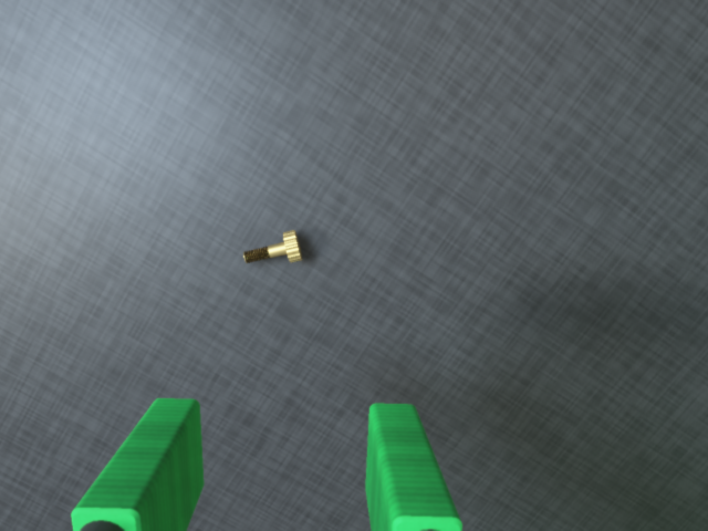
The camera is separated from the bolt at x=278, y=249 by 18.1cm.
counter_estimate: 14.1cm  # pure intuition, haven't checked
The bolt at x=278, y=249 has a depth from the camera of 18.1cm.
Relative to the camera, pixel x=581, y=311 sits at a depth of 21.1cm.
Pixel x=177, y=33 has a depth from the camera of 16.9cm.
